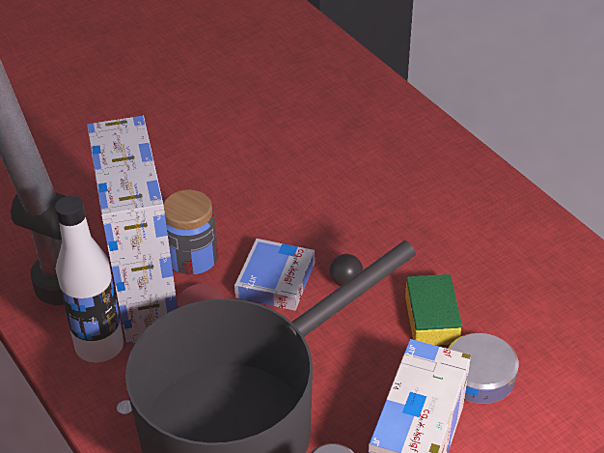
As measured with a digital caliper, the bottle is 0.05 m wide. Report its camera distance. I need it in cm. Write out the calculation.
True span ≈ 5.0 cm (given)
Endpoints: (59, 284), (110, 273)
Span in the image = sqrt((110 - 59)^2 + (284 - 273)^2) = 52 px
Focal length ≈ 1130 px
Distance from the camera = focal length * true span / span in the image = 1130 * 5.0 / 52 = 108.7 cm
